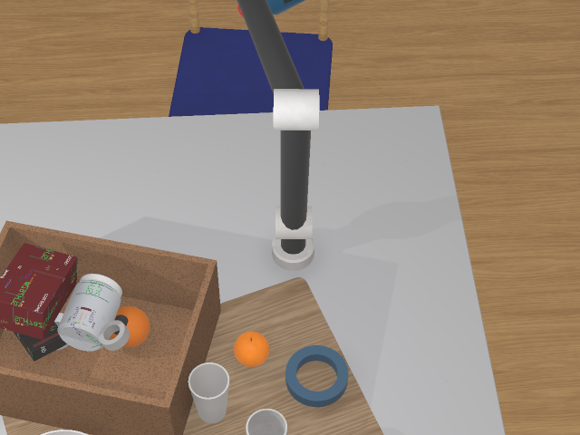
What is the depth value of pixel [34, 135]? 229 cm
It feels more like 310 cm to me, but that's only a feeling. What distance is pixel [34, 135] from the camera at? 229 cm
